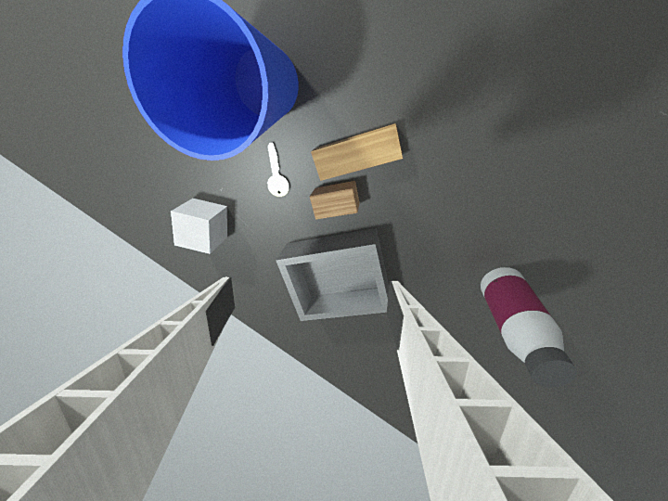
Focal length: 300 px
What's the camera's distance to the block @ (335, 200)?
27.7 cm
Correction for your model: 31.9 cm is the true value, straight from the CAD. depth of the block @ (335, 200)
31.9 cm
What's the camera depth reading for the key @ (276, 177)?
34.5 cm
